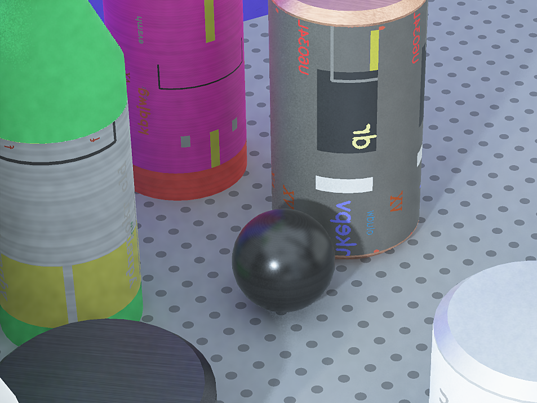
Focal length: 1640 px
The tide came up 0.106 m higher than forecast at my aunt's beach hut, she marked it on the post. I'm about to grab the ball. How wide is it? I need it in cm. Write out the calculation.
Distance from the camera ≈ 66.9 cm
Edge pixels: (231, 260), (334, 260)
Span in pixels = 334 − 231 = 103 px
True span = distance from the camera × span in pixels ÷ focal length = 66.9 × 103 ÷ 1640 = 4.2 cm
